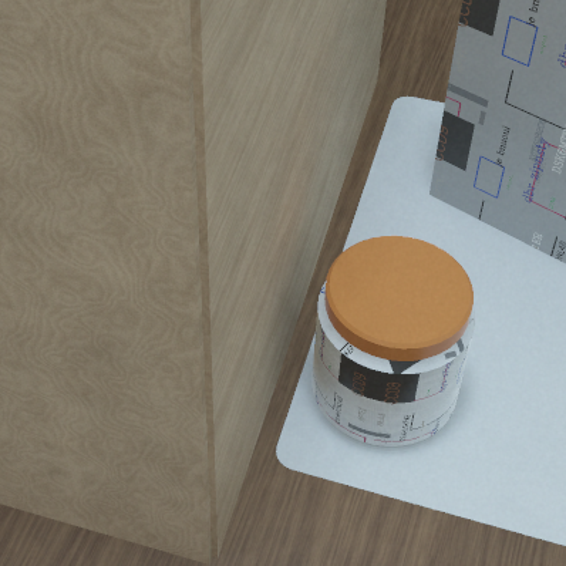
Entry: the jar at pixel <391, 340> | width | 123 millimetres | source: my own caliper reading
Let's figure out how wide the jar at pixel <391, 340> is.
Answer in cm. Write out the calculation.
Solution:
Physical size ≈ 12.3 cm (as stated)
There's nothing to calculate: the width is 12.3 cm.
